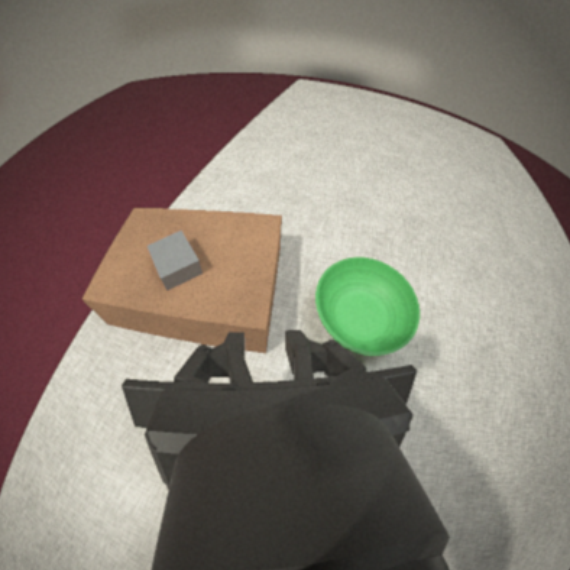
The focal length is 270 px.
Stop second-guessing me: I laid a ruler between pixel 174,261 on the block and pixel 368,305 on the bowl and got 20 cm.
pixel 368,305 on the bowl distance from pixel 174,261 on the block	20 cm
